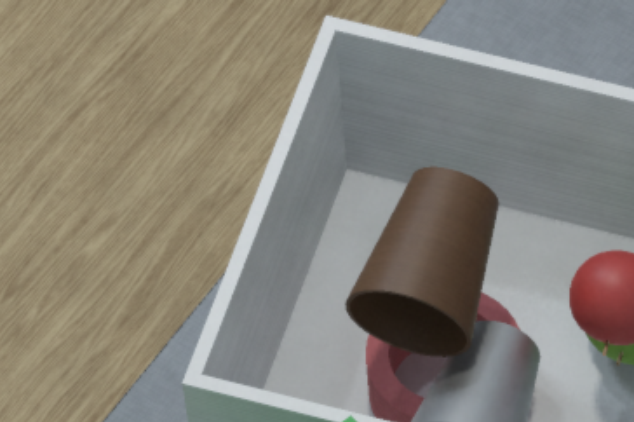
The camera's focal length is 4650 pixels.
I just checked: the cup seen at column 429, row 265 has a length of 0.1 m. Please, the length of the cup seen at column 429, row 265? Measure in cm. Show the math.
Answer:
True size = 10.0 cm (as stated)
Answer: 10.0 cm
